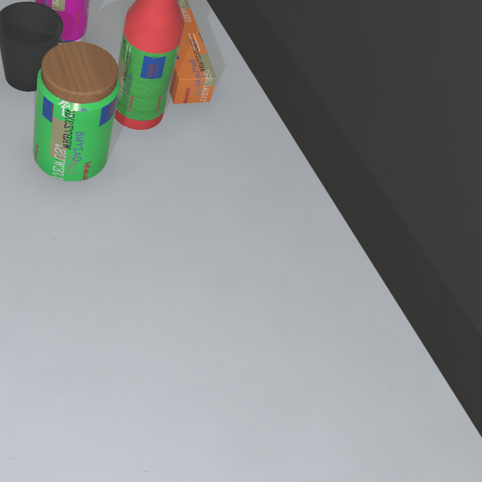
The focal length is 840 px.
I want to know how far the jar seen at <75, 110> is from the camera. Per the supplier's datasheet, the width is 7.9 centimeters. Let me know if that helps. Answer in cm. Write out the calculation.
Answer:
True size: about 7.9 cm (from the question)
Edges: (35, 109), (115, 113)
Size in the image = sqrt((115 - 35)^2 + (113 - 109)^2) = 80 px
Distance = focal length * true size / size in the image = 840 * 7.9 / 80 = 83.0 cm
